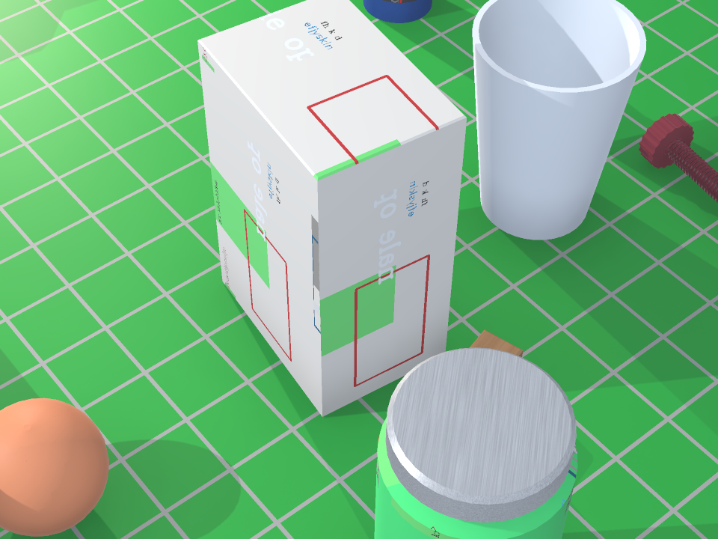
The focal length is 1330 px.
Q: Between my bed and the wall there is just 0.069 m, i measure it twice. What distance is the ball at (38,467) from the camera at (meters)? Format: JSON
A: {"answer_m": 0.528}
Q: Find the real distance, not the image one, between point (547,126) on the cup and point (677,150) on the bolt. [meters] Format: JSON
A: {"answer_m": 0.121}
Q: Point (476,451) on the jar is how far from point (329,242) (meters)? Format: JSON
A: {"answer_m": 0.125}
